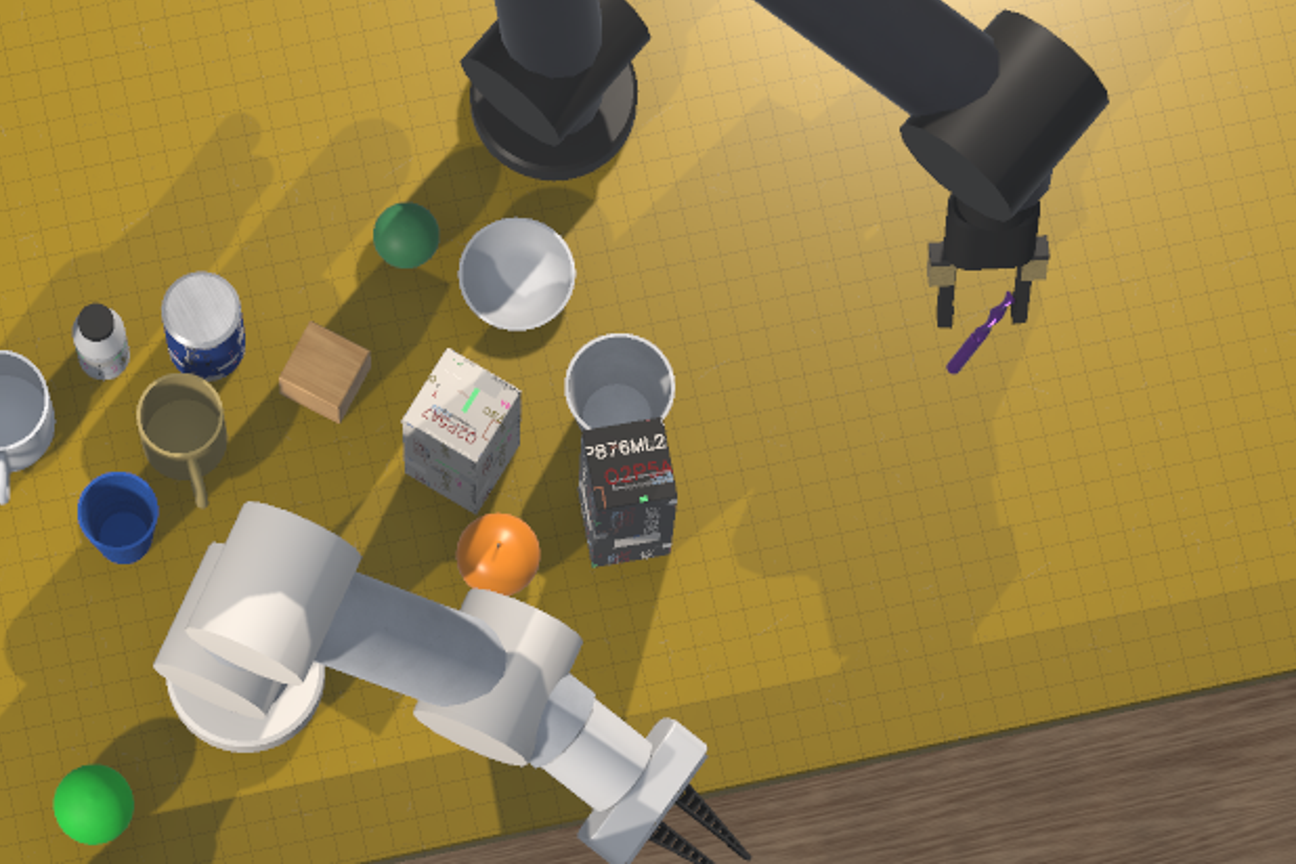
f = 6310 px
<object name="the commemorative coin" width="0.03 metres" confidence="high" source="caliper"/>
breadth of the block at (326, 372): 0.06 metres.
